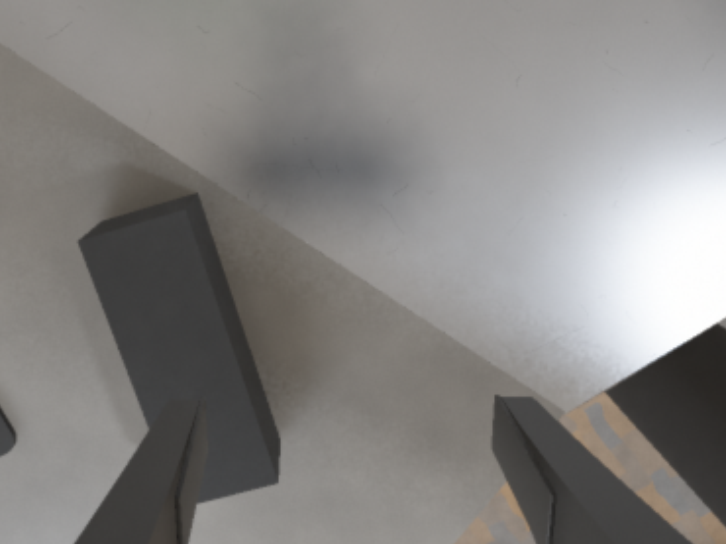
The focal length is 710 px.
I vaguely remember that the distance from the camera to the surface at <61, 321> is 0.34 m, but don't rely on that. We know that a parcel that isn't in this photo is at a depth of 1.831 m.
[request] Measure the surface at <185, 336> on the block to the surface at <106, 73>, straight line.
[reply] Approximately 0.094 m.
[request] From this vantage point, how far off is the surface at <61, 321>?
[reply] Approximately 0.257 m.
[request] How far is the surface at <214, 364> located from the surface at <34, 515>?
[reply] Approximately 0.115 m.
